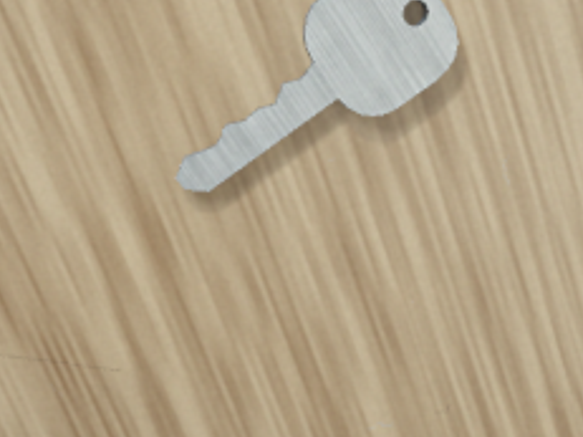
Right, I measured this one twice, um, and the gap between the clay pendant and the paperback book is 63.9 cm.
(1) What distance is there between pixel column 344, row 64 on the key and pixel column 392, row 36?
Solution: 0.8 cm
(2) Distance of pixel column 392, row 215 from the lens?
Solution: 16.8 cm
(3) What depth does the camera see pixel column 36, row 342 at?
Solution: 16.6 cm
